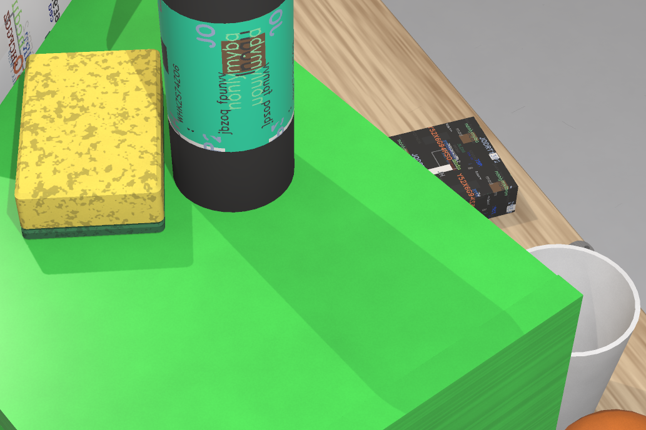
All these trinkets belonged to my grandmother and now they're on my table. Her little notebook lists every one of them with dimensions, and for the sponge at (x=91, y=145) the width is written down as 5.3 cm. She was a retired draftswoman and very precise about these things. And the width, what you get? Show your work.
Physical span ≈ 5.3 cm (from the question)
So the width is 5.3 cm.
